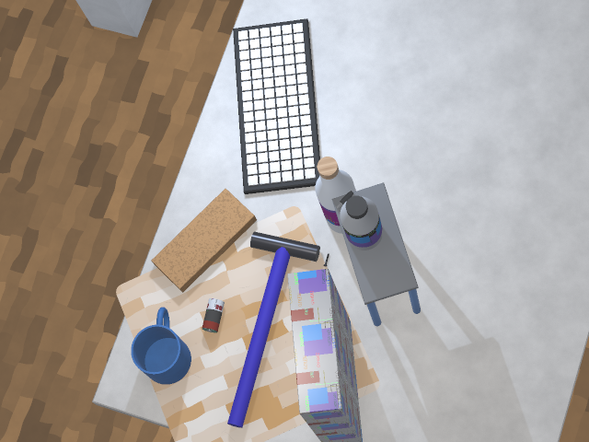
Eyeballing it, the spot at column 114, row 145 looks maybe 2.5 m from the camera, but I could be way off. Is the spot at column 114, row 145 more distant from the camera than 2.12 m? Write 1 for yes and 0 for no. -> 1
